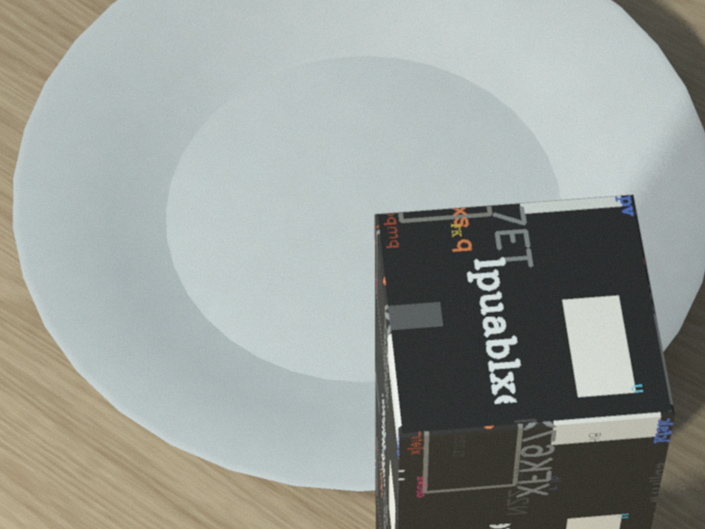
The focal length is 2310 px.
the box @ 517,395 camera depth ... 23.4 inches
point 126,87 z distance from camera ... 34.9 inches
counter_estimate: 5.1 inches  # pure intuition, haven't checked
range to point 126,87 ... 34.9 inches
